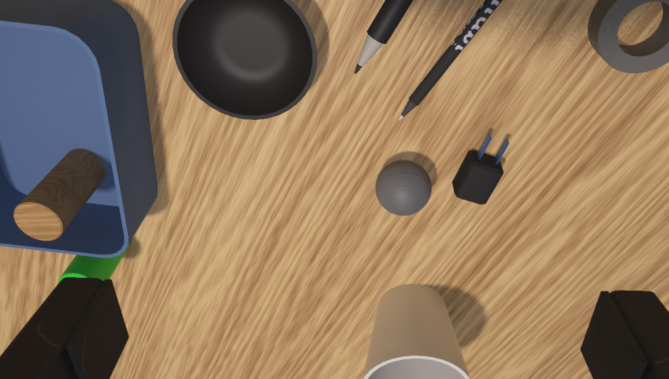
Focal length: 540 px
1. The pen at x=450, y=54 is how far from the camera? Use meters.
approximately 0.337 m
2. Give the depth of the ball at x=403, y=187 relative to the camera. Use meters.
approximately 0.362 m
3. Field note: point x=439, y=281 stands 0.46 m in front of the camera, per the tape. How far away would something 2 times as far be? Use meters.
0.92 m
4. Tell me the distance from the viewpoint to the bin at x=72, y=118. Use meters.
approximately 0.391 m
